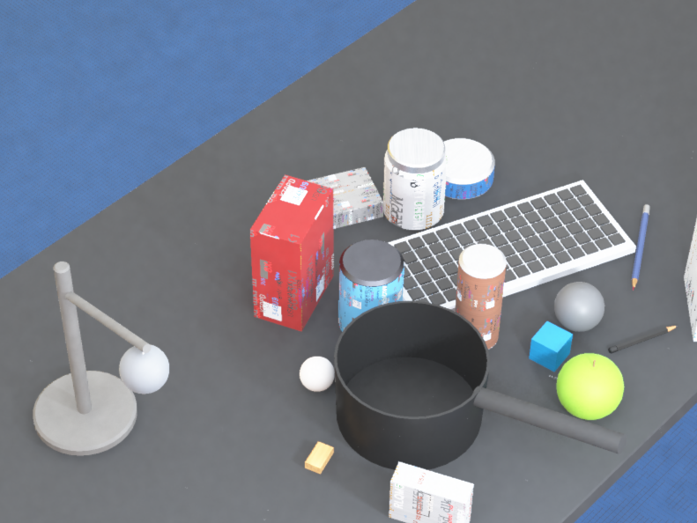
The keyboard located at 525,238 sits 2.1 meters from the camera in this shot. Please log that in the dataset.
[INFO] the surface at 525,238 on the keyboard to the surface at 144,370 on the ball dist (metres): 0.6
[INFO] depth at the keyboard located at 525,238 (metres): 2.1
